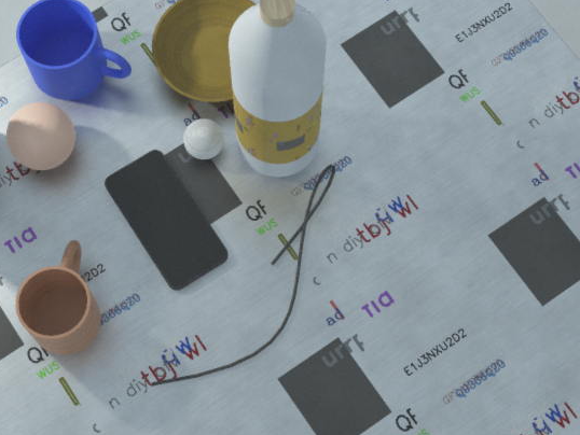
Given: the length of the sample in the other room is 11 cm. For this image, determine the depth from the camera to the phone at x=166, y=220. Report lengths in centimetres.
approximately 131.3 centimetres
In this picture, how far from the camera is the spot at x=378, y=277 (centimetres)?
approximately 130.4 centimetres
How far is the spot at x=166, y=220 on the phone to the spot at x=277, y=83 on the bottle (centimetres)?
approximately 26.3 centimetres
